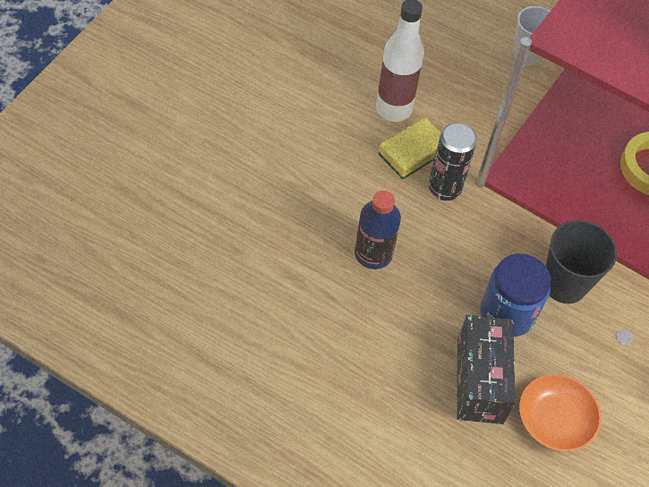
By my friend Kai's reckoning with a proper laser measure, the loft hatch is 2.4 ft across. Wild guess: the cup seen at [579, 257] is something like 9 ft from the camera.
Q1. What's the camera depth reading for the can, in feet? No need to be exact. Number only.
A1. 5

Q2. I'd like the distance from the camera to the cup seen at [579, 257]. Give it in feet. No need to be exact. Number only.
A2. 5

